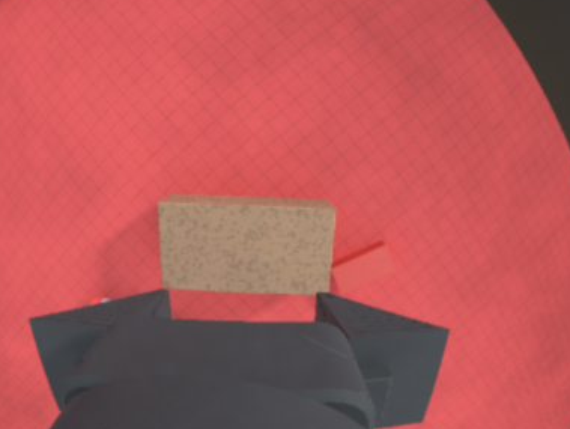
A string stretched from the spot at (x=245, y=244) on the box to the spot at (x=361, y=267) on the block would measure 86 mm.
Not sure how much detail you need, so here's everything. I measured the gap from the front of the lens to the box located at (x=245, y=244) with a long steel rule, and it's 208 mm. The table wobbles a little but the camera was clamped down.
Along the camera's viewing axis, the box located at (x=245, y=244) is 208 mm out.
